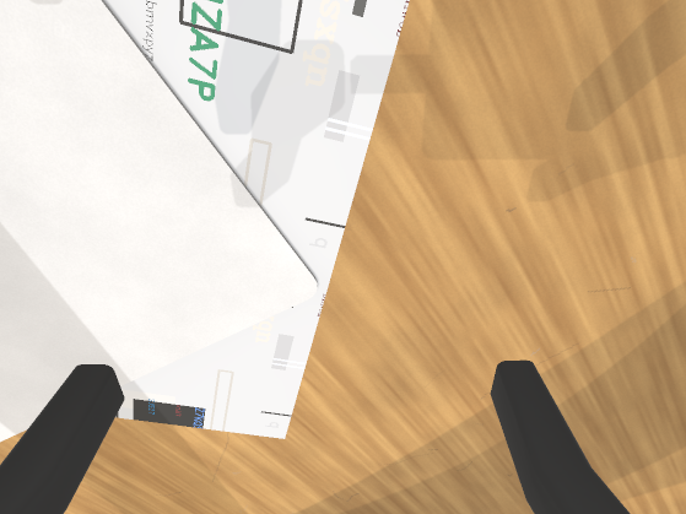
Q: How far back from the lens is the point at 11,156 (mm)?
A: 153 millimeters
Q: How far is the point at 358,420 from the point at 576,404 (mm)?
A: 111 millimeters
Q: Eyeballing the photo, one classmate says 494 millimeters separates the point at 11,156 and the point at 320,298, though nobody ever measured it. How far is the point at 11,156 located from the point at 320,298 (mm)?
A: 117 millimeters
